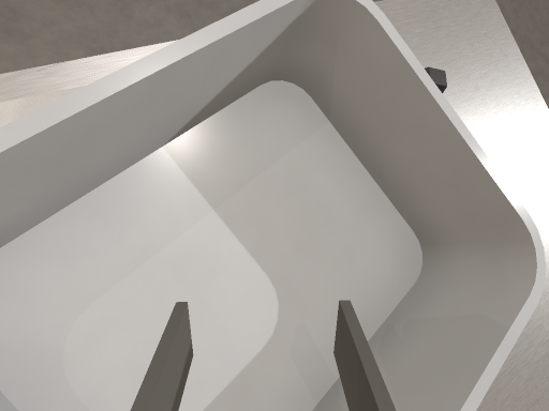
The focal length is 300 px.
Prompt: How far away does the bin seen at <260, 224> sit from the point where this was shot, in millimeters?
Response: The distance from the camera to the bin seen at <260, 224> is 217mm.

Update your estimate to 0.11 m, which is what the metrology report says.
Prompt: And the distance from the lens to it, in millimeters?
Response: The range from the camera to the bin seen at <260, 224> is 110mm.

